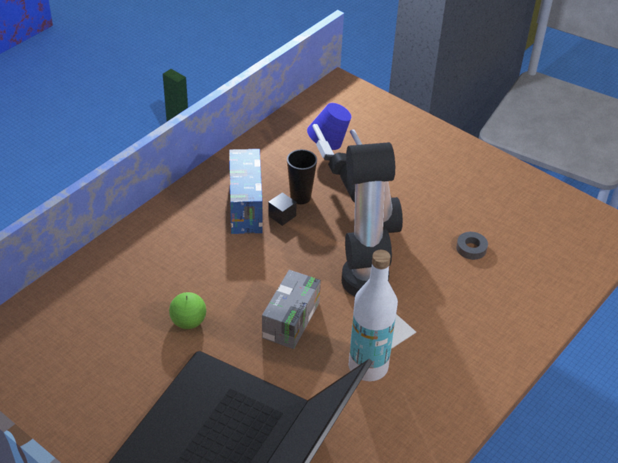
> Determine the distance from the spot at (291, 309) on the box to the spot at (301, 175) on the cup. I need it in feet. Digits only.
1.2
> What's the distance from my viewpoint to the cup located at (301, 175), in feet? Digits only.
7.1
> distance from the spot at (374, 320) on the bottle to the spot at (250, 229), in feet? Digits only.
1.6
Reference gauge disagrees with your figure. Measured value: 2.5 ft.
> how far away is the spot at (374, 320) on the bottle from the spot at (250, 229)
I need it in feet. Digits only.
2.5
